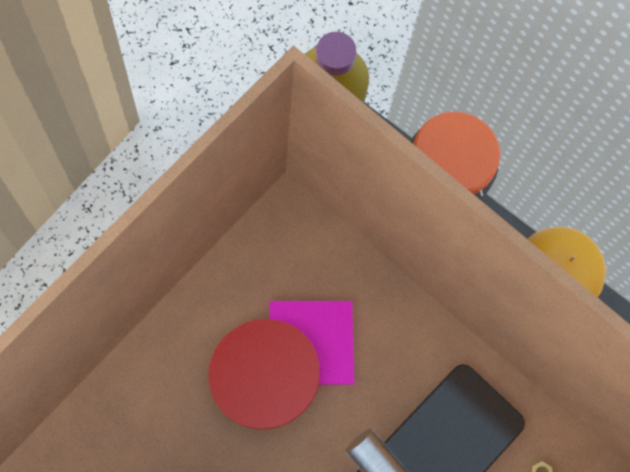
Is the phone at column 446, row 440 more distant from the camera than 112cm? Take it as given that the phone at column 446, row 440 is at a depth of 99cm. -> no
